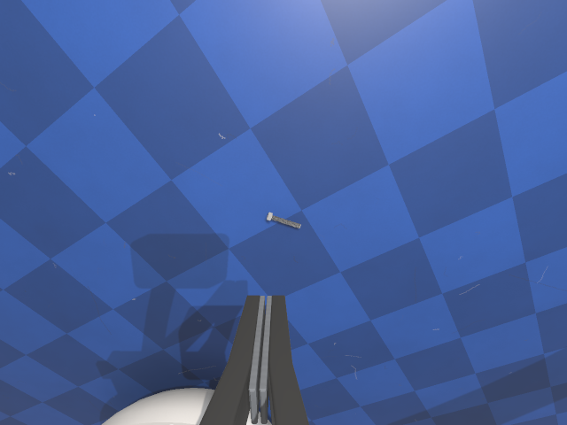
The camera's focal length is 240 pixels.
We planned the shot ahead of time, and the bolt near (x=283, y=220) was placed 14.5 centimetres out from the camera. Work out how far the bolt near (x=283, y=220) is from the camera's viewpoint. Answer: 14.5 centimetres, as you mentioned.
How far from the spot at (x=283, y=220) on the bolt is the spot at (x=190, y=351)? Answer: I get 15 centimetres.
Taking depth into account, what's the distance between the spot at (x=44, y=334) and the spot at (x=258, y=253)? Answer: Straight line: 19.7 centimetres.
